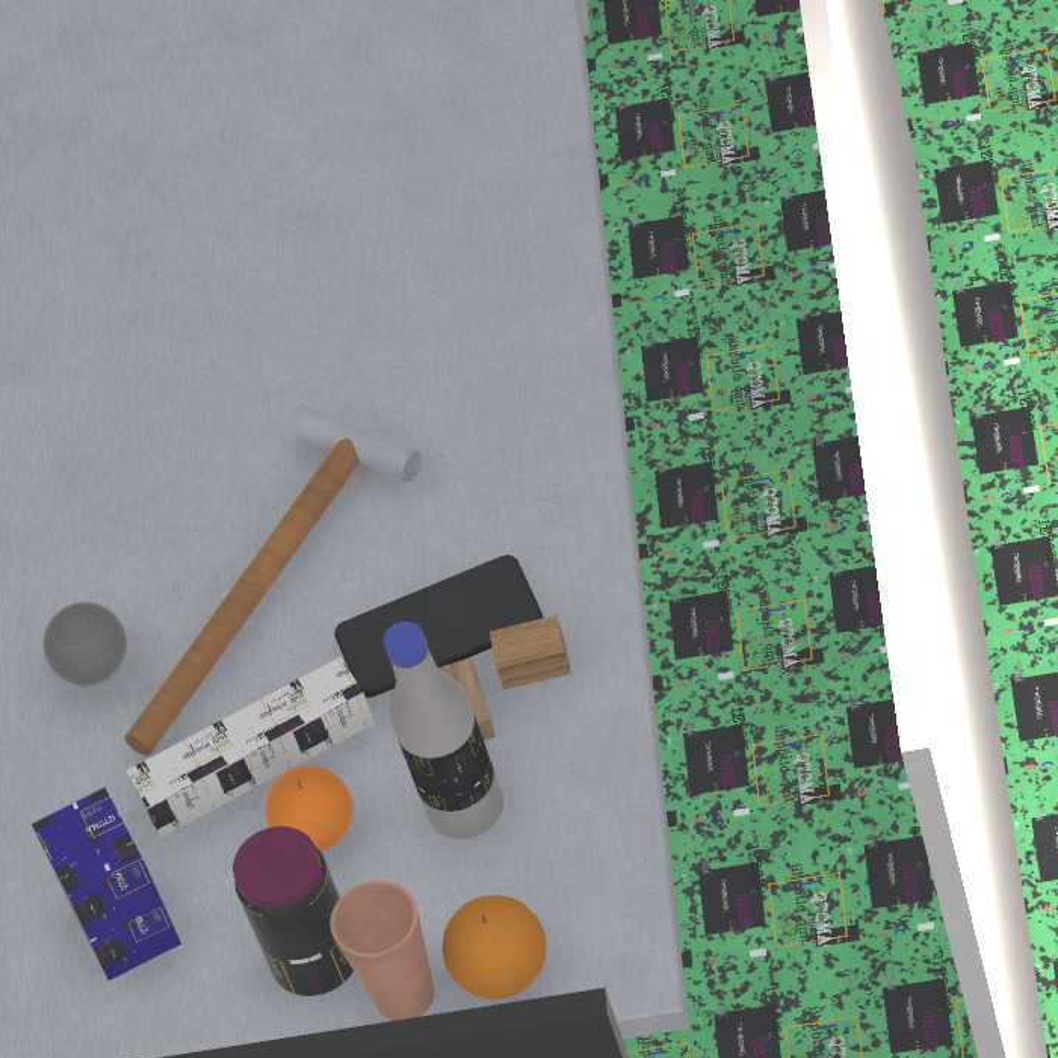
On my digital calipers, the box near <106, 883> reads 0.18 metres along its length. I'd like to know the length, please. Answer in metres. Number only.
0.18

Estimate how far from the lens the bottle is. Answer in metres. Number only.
5.6

